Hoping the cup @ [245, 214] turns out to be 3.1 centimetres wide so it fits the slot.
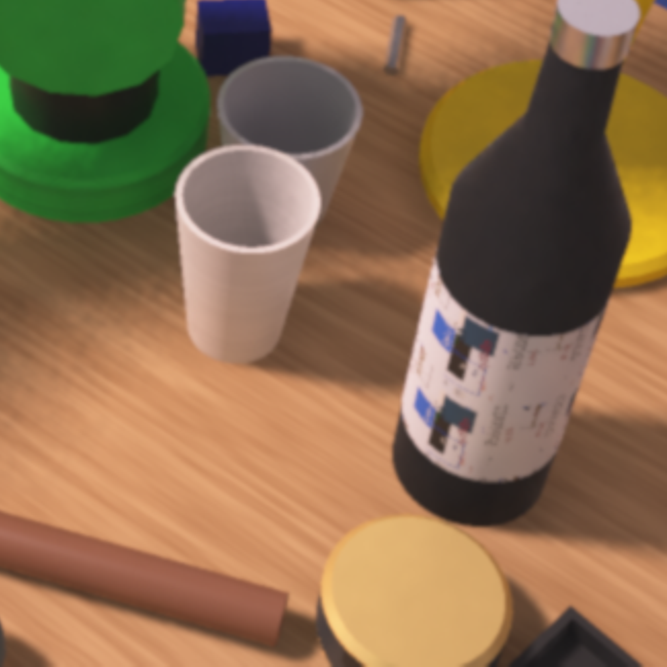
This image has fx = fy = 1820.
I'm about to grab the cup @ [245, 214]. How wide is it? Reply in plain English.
It's about 6 centimetres across.

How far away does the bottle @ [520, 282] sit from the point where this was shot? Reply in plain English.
Looks like 74.1 centimetres.

